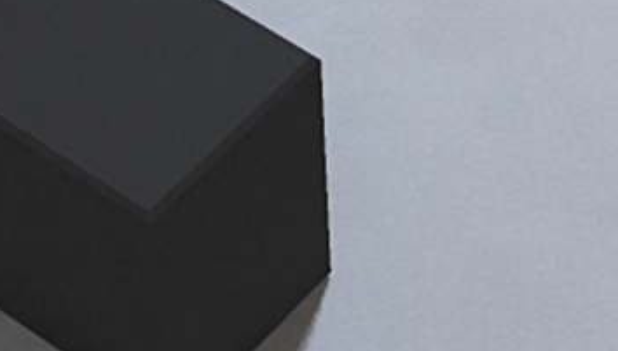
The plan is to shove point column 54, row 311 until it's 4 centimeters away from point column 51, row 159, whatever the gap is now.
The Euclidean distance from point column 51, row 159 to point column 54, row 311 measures 3 centimeters.
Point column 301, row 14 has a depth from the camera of 36 centimeters.
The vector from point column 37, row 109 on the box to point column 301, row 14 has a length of 7 centimeters.
